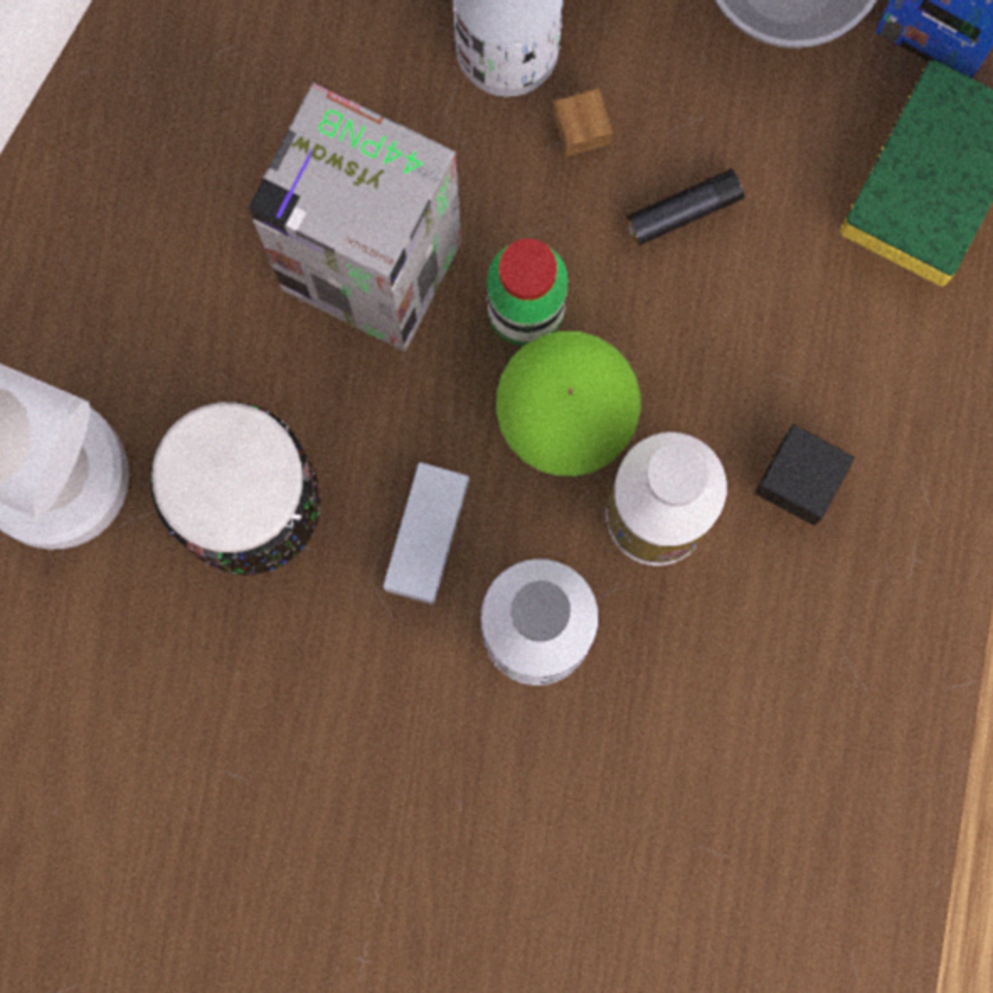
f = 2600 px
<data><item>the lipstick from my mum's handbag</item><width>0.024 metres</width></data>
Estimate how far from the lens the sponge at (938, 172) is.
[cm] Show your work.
True size ≈ 6.6 cm
Opposite edges: (884, 144), (991, 200)
Size in pixels = √((991 − 884)² + (200 − 144)²) = 121 px
Distance = focal length × true size ÷ size in pixels = 2600 × 6.6 ÷ 121 = 141.8 cm
